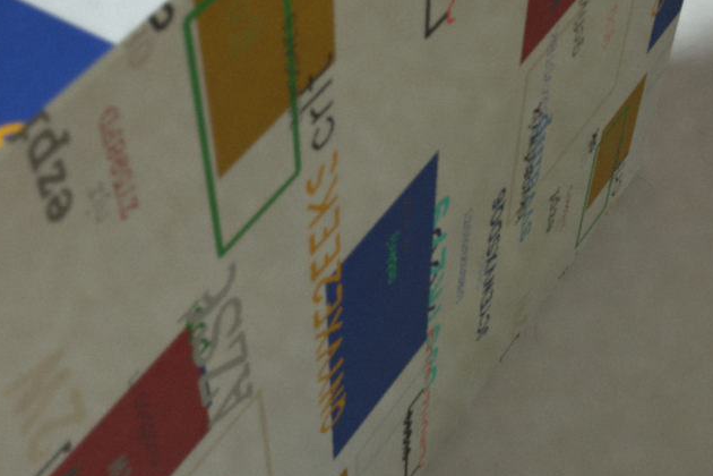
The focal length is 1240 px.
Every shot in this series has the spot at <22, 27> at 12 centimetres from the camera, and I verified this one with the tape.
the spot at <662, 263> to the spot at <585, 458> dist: 6.5 centimetres
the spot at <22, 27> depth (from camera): 12 centimetres
